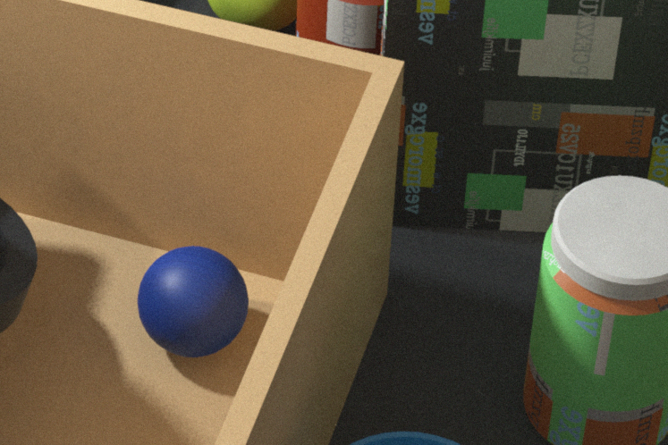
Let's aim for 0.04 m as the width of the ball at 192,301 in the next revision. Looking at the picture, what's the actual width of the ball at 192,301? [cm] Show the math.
Depth ≈ 131.8 cm
Endpoints: (154, 262), (232, 340)
Size in pixels = √((232 - 154)² + (340 - 262)²) = 110 px
Focal length ≈ 2610 px
True size = depth · size in pixels / focal length = 131.8 · 110 / 2610 = 5.6 cm
